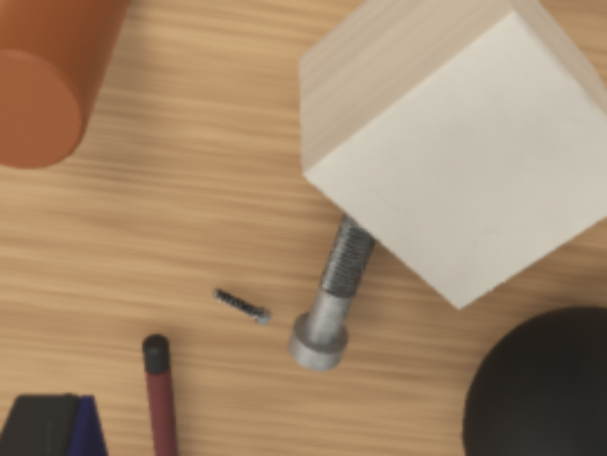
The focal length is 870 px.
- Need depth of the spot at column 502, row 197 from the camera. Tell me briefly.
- The spot at column 502, row 197 sits about 16.2 centimetres away.
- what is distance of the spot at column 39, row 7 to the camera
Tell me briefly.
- The depth is 14.3 centimetres.
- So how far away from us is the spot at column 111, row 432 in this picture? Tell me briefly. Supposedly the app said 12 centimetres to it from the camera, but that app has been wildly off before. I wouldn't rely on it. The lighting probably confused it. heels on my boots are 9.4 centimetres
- The camera is 27.5 centimetres from the spot at column 111, row 432.
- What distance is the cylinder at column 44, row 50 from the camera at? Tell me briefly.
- Close to 13.4 centimetres.
